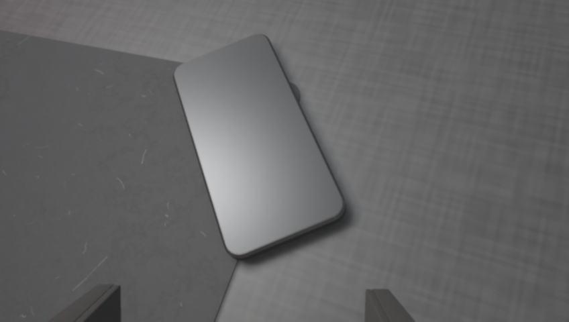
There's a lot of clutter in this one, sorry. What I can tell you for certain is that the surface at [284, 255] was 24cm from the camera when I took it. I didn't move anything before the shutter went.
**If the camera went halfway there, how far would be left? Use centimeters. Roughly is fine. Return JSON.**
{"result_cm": 12}

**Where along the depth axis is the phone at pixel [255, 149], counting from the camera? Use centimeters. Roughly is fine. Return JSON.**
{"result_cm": 26}

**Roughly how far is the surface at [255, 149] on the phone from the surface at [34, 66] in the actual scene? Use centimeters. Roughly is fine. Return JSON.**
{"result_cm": 20}

